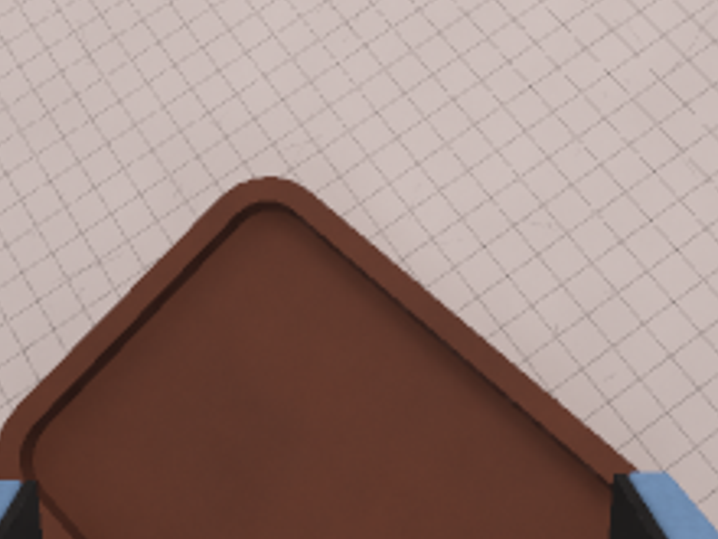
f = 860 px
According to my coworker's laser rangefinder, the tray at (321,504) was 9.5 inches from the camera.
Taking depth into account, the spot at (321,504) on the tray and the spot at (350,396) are 1.2 inches apart.
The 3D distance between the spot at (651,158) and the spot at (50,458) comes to 7.8 inches.
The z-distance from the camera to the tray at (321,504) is 9.5 inches.
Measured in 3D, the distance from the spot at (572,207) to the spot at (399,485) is 3.8 inches.
